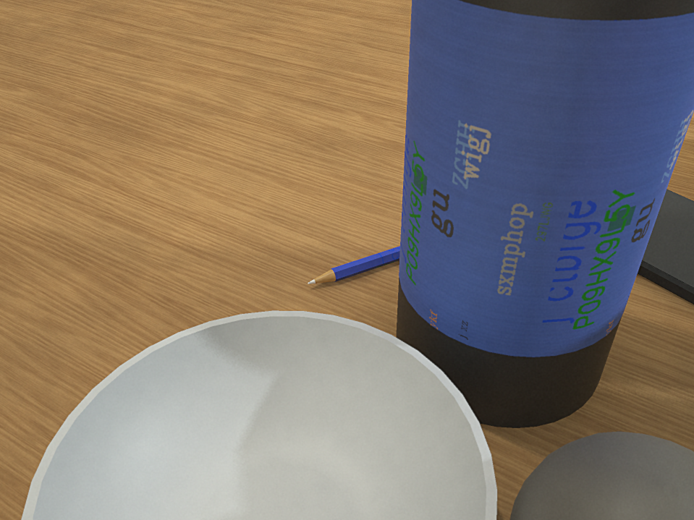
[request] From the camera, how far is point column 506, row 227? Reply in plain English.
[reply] Depth: 19.1 cm.
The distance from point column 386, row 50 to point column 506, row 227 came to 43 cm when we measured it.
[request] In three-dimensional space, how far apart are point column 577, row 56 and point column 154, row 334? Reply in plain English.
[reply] 22.8 cm
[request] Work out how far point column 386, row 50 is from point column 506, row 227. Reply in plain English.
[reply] Straight line: 43 cm.
